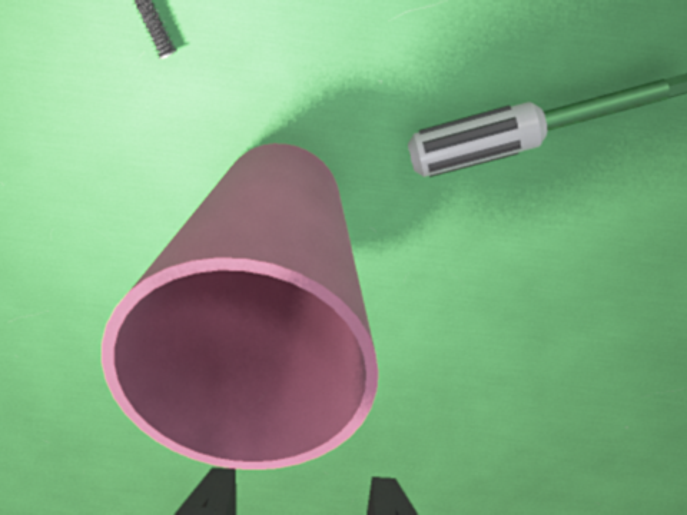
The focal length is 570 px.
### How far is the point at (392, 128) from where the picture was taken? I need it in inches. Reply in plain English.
8.5 in.

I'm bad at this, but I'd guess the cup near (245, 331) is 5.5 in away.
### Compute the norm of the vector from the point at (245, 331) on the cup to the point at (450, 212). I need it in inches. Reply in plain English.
Just about 3.8 in.

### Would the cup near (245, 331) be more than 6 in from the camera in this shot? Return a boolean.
True

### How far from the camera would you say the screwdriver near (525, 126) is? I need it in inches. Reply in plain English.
About 7.9 in from the camera.

